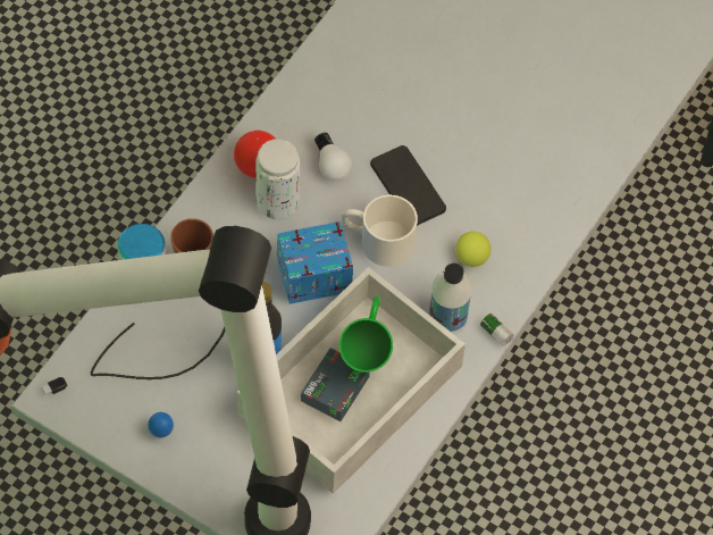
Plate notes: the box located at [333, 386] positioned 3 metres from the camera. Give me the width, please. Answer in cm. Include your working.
Distance from the camera = 300.0 cm, as given
Opposite edges: (313, 372), (354, 399)
Size in the image = √((354 - 313)² + (399 - 372)²) = 49 px
Focal length ≈ 2650 px
Physical size = distance from the camera × size in the image / focal length = 300.0 × 49 / 2650 = 5.5 cm
